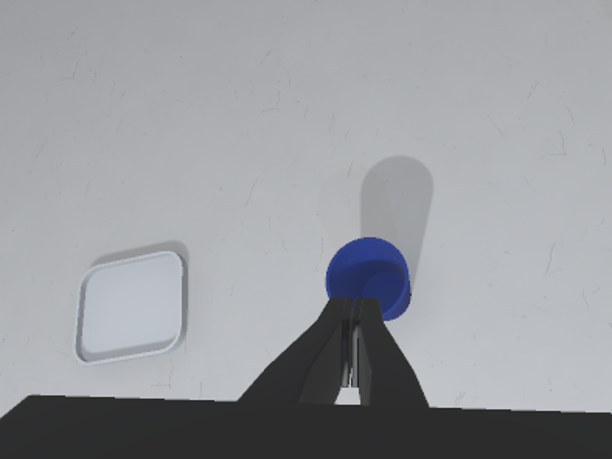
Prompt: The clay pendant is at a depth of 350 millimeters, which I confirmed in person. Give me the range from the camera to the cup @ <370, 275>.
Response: It's about 487 millimeters away.

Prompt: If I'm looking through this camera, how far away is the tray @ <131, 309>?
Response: About 583 millimeters from the camera.

